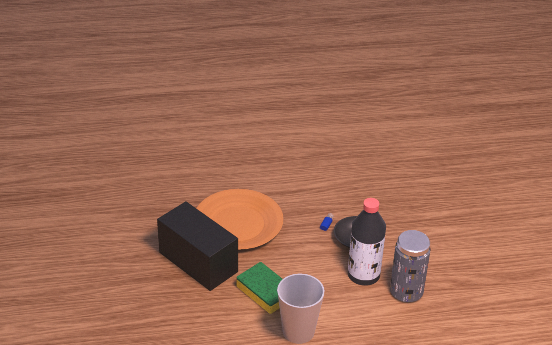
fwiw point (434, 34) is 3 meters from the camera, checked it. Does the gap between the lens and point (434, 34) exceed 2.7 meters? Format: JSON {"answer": true}
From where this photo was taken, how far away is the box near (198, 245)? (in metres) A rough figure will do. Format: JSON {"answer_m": 2.2}
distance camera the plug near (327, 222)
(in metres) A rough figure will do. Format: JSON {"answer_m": 2.4}
